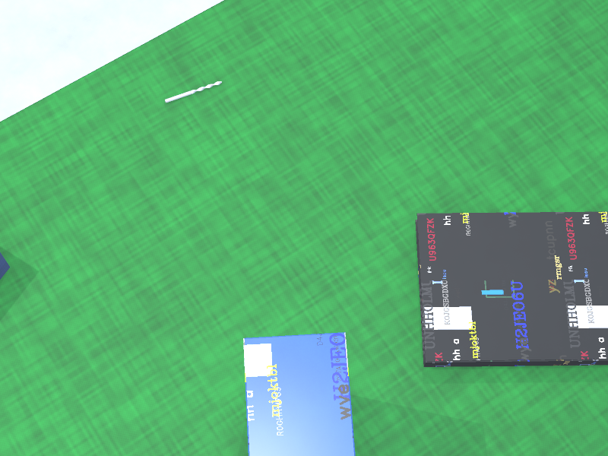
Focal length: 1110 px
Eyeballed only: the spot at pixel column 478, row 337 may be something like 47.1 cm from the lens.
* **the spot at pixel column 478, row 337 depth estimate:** 89.3 cm
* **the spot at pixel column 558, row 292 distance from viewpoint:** 90.9 cm
